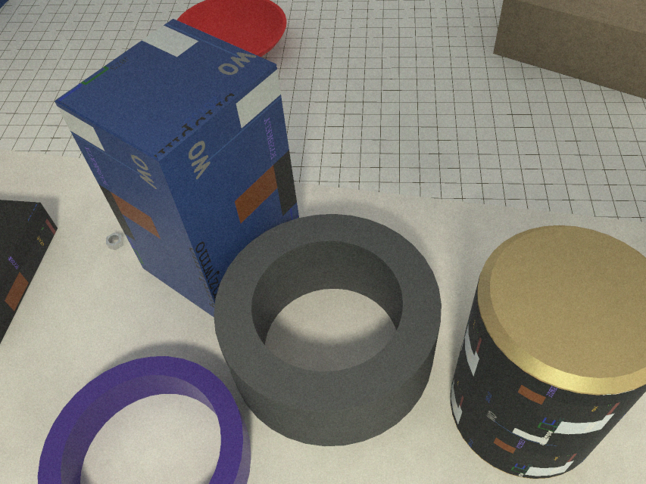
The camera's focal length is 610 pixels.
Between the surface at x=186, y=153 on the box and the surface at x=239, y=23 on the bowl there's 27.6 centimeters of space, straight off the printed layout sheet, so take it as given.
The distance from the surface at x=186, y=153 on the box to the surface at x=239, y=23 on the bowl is 27.6 centimeters.
